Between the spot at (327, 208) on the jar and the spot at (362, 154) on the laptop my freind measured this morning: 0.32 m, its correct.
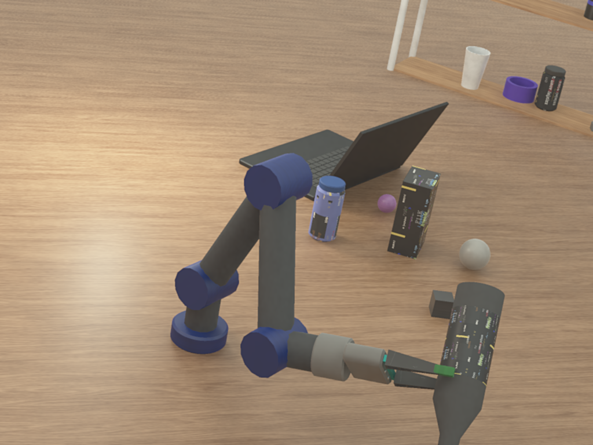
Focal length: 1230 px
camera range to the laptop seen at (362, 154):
3.75 m
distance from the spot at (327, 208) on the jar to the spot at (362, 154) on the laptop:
0.32 m
